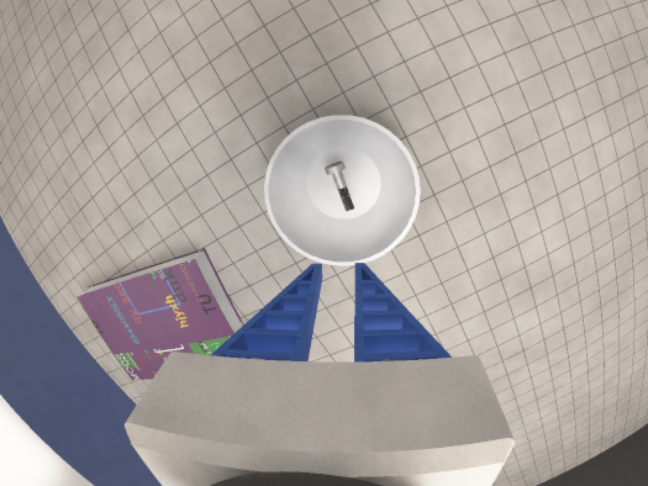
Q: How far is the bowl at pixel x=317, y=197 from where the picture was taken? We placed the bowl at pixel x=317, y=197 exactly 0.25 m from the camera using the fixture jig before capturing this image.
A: 0.25 m
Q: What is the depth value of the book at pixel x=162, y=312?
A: 0.286 m
